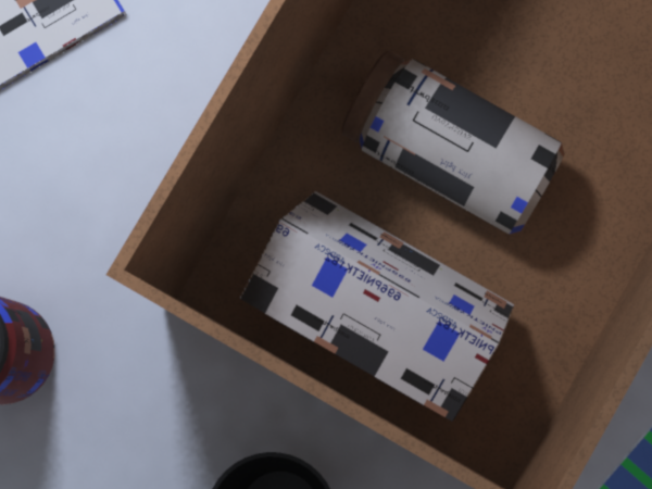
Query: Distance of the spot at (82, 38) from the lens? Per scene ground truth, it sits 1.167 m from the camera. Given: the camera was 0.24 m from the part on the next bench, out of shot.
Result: 1.167 m
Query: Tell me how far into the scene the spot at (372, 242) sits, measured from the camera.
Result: approx. 1.07 m
